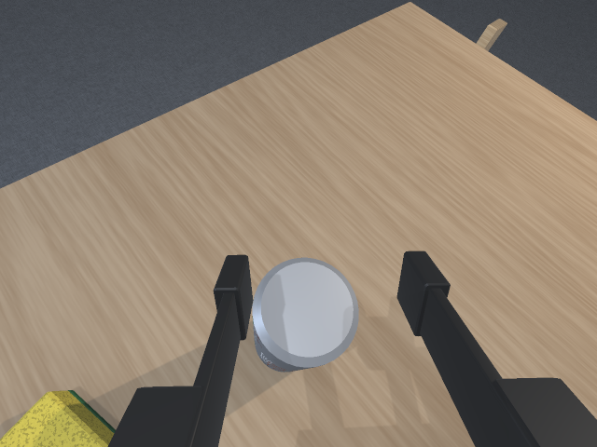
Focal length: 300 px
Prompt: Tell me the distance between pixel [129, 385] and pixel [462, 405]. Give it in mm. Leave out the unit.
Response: 248

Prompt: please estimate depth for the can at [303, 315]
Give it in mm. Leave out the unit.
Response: 141

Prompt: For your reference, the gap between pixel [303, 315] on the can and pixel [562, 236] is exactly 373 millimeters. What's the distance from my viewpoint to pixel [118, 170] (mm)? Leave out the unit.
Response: 318

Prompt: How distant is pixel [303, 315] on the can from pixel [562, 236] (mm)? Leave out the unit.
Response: 373

